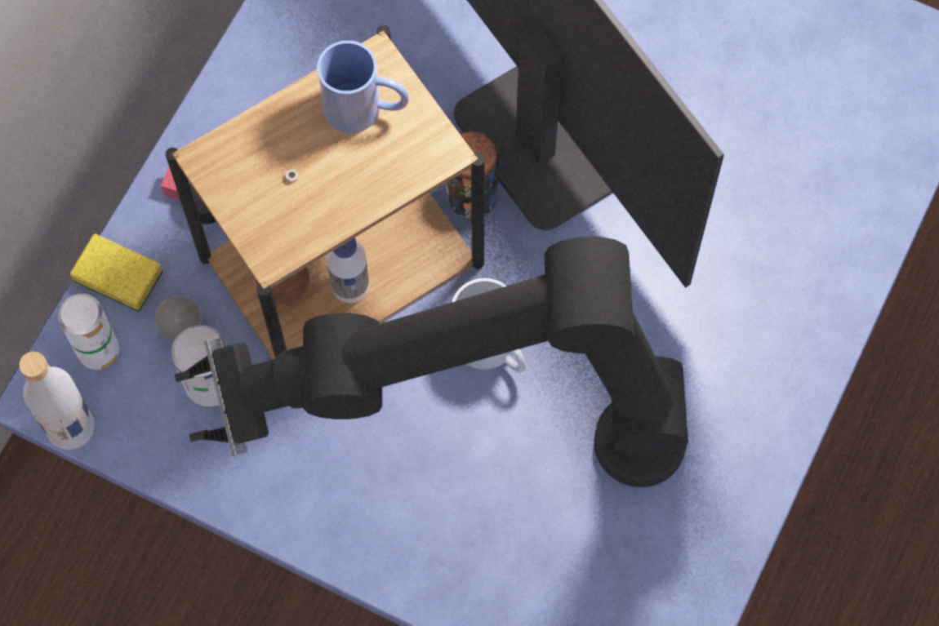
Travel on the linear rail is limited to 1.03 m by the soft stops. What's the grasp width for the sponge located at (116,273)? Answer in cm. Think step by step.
Depth ≈ 259.4 cm
Edge pixels: (105, 296), (127, 249)
Size in pixels = √((127 − 105)² + (296 − 249)²) = 52 px
Focal length ≈ 2050 px
True size = depth × size in pixels / focal length = 259.4 × 52 / 2050 = 6.6 cm
